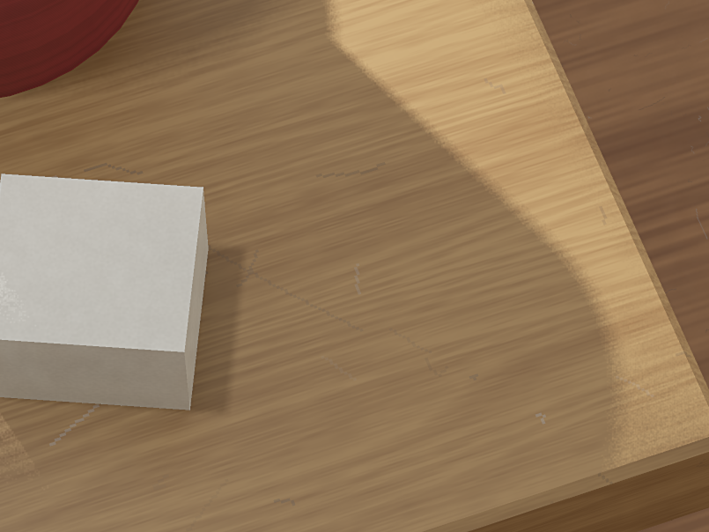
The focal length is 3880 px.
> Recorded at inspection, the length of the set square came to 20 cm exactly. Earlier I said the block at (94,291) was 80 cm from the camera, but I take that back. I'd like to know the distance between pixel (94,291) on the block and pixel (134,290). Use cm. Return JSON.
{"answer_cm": 0.7}
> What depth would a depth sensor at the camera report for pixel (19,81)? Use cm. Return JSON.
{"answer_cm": 76}
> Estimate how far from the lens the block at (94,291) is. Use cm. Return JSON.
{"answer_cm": 71.5}
